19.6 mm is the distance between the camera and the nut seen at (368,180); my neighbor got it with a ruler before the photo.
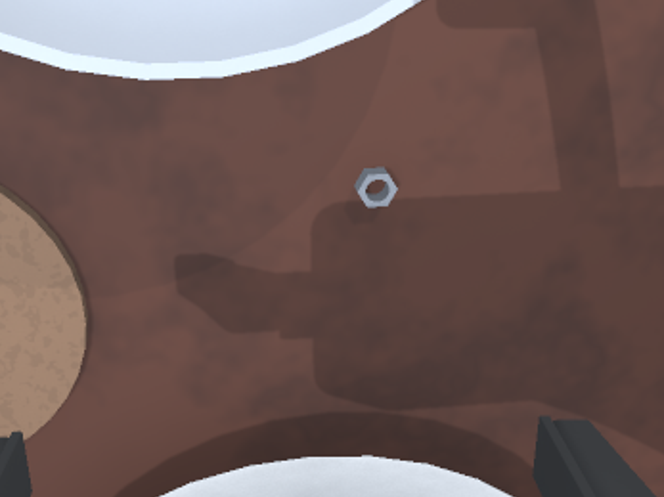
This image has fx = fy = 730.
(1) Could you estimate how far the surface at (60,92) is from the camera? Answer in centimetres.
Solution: It's 17.6 cm away.
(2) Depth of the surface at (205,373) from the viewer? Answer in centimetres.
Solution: Estimated at 22.2 cm.
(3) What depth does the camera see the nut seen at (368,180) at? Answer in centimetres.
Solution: About 19.6 cm, going by the photo. Is 19.6 mm a typo?
